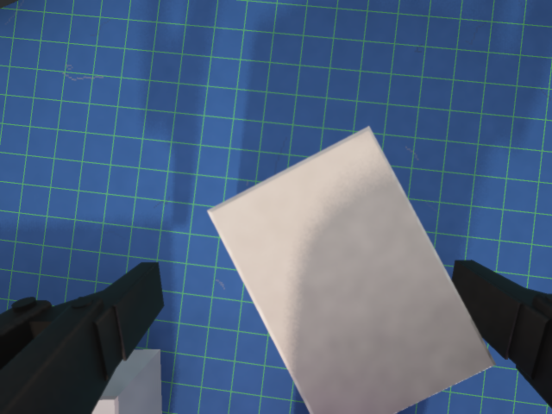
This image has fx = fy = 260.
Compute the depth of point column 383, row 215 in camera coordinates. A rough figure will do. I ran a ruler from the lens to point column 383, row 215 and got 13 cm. 13 cm
